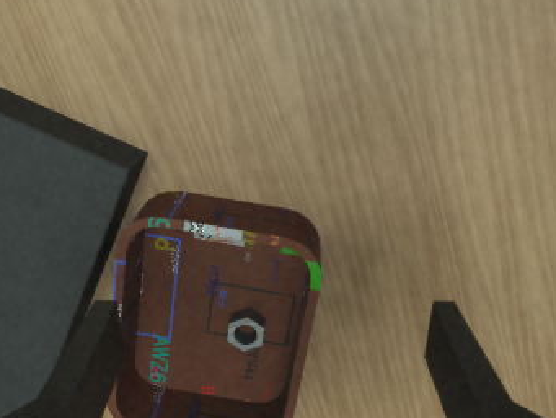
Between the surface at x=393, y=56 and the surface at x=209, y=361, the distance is 17cm.
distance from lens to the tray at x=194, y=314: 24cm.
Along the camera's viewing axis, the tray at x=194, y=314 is 24cm out.
